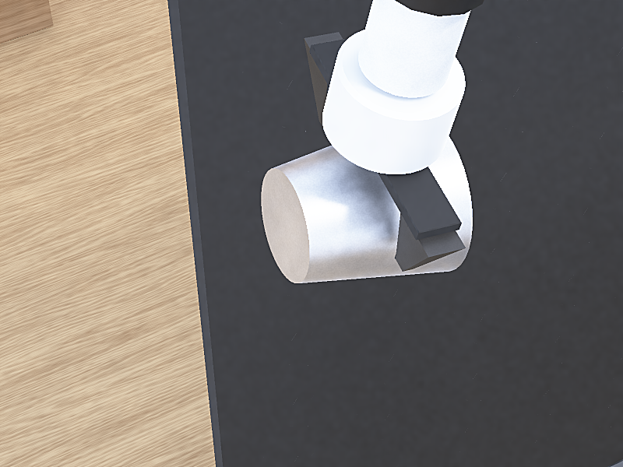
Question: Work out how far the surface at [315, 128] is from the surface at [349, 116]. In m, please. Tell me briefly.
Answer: About 0.458 m, straight-line.

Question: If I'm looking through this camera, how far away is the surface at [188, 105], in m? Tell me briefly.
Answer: Looks like 1.052 m.

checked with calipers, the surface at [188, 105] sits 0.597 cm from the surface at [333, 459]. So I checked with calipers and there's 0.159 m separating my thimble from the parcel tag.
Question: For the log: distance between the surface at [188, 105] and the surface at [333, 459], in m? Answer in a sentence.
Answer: It looks closer to 0.597 m, so I'd double-check that 0.597 cm.

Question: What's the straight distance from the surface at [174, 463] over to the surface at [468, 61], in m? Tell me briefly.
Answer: Roughly 0.959 m.

